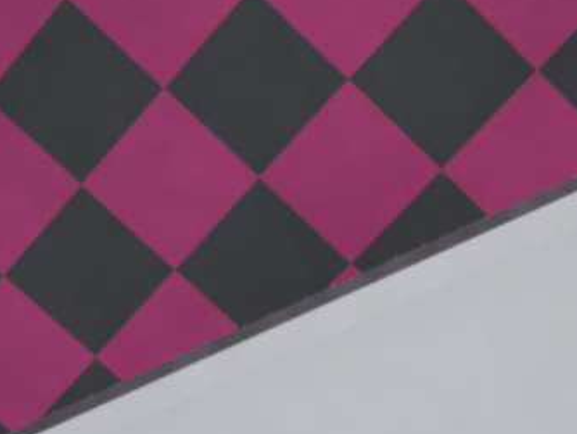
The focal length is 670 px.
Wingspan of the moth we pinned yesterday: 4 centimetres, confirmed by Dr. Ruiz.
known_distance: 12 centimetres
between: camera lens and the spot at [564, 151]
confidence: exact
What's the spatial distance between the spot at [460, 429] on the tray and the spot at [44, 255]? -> Approx. 8 centimetres.
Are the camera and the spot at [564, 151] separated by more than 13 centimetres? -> No.
